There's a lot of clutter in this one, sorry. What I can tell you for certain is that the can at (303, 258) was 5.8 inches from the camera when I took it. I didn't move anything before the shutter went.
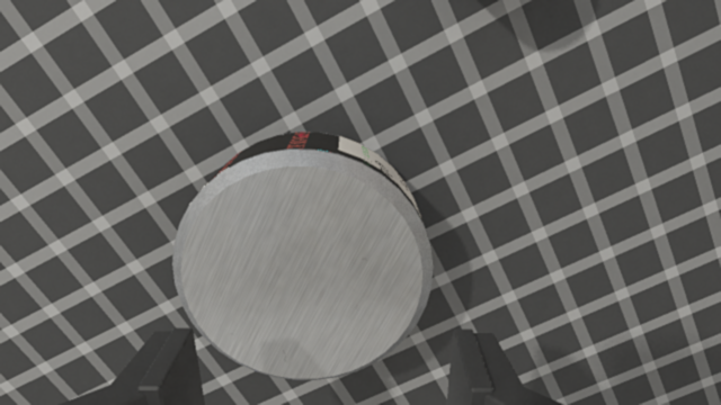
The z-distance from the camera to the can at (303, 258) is 5.8 inches.
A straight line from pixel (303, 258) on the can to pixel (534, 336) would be 4.5 inches long.
